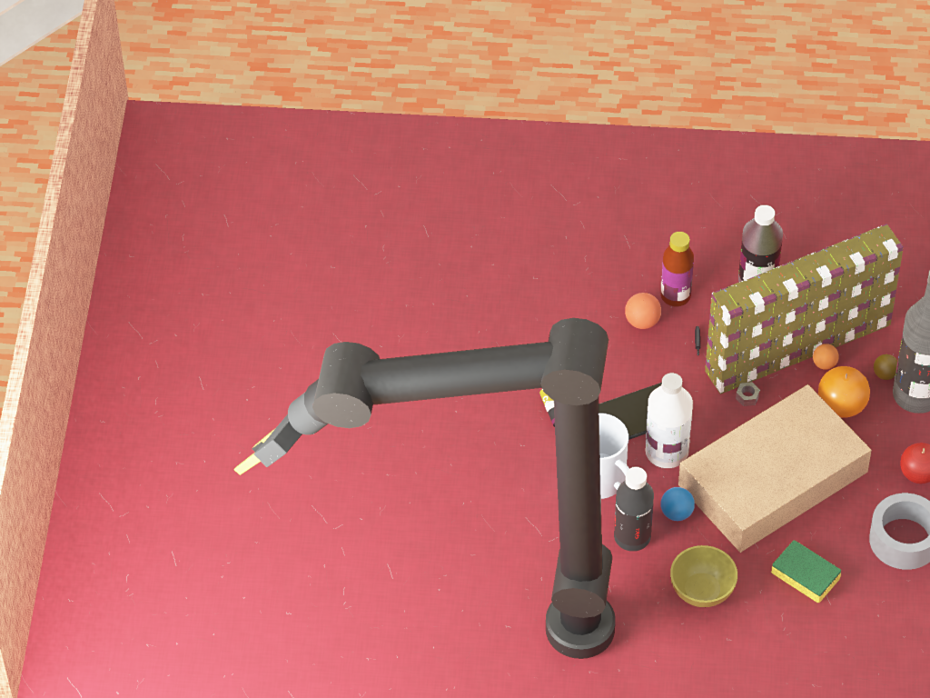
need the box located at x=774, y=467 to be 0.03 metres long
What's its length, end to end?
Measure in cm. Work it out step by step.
Depth: about 472.4 cm
Edges: (703, 512), (844, 422)
Span in the image = sqrt((844 - 703)^2 + (512 - 422)^2) = 167 px
Focal length: about 3140 px
Real span = depth * span in the image / focal length = 472.4 * 167 / 3140 = 25.1 cm
